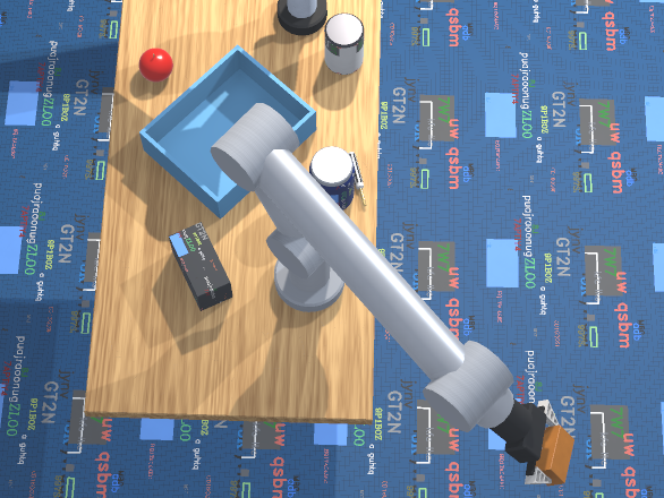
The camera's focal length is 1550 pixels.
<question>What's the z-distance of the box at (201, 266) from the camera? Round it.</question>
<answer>2.7 meters.</answer>
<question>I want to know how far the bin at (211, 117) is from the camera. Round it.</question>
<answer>2.9 meters.</answer>
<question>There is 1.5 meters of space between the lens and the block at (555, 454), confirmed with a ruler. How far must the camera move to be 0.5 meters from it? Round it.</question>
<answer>1 meter.</answer>
